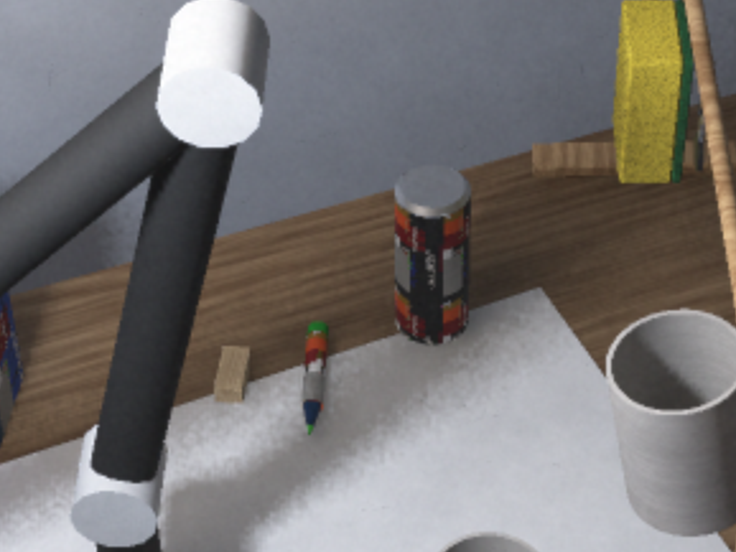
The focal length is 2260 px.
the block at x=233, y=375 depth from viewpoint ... 1596 mm.
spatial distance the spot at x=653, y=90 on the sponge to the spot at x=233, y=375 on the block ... 368 mm.
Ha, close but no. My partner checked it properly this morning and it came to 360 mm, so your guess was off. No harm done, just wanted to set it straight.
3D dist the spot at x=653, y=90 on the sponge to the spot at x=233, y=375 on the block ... 360 mm.
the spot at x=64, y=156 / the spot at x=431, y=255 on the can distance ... 454 mm.
